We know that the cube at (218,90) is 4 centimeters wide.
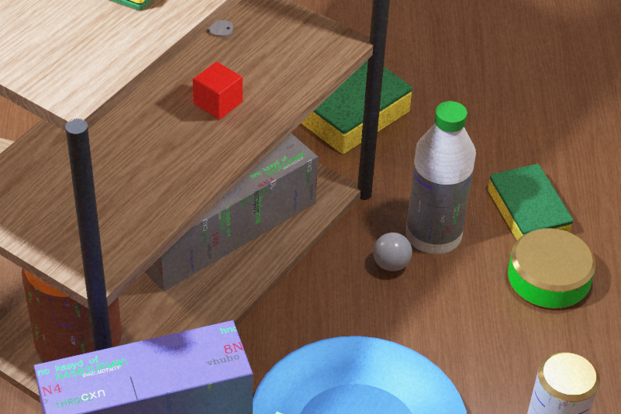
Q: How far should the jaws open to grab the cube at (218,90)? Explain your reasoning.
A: Physical size = 4.0 cm, as given
No estimate is needed, so the answer is 4.0 cm.
